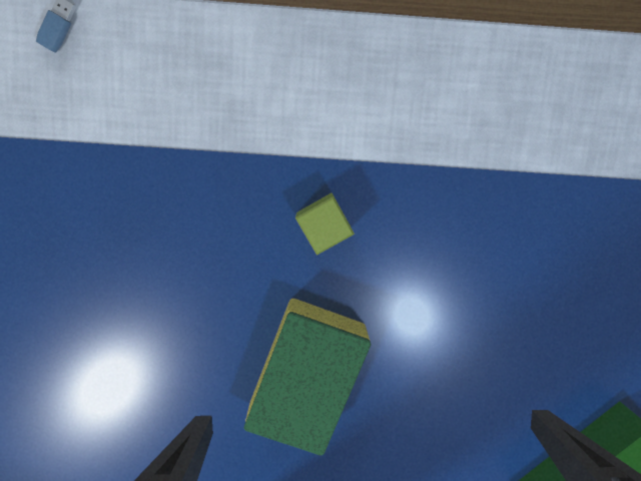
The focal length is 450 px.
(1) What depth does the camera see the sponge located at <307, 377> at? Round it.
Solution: 34 centimetres.
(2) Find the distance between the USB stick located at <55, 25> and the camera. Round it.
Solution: 32 centimetres.
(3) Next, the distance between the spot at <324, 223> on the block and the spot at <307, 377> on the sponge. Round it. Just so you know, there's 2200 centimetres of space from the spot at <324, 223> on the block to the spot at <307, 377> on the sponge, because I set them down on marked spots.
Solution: It looks closer to 12 centimetres, so I'd double-check that 2200 centimetres.
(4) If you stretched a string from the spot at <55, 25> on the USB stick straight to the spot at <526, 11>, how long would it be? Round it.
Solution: 114 centimetres.
